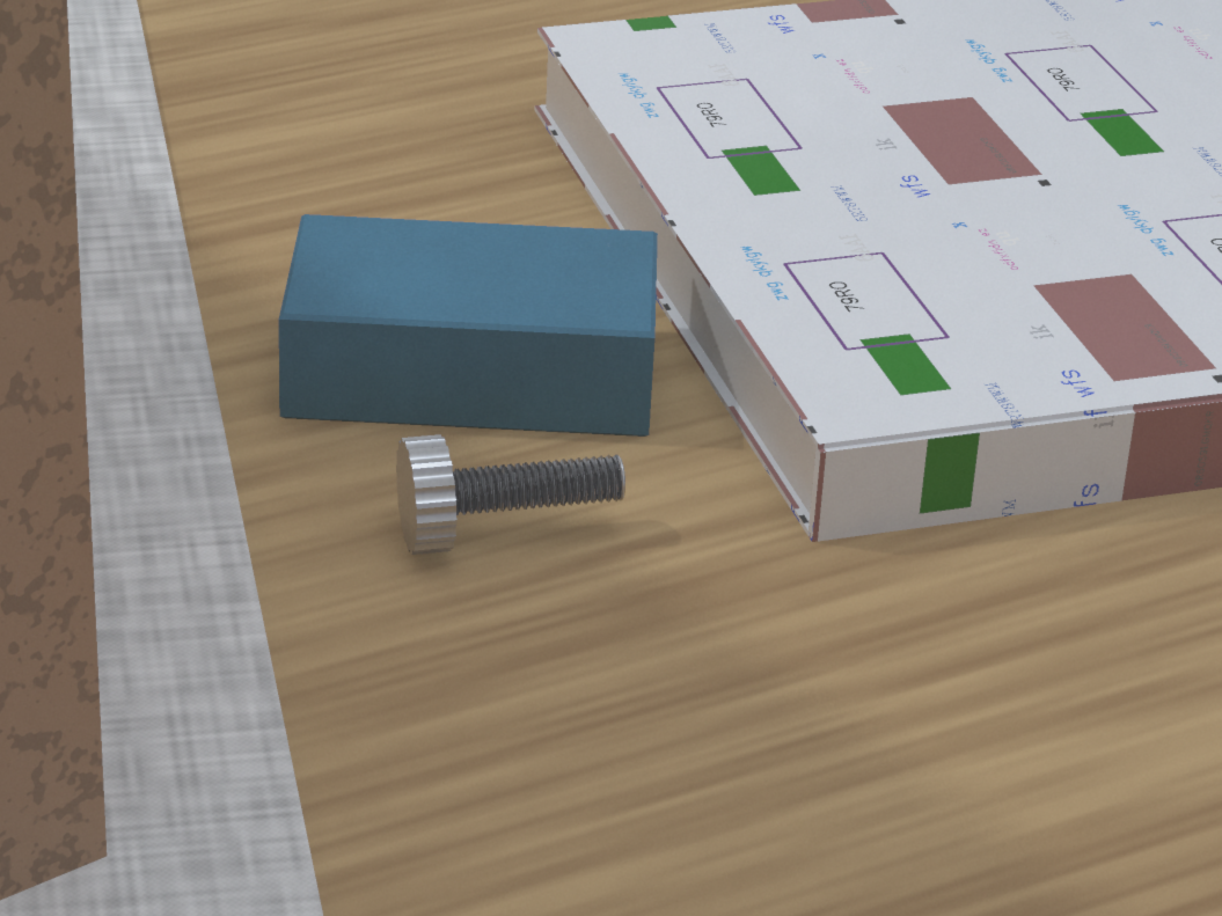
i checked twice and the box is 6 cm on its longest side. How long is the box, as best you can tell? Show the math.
Physical span ≈ 6.0 cm (given)
There's nothing to calculate: the length is 6.0 cm.
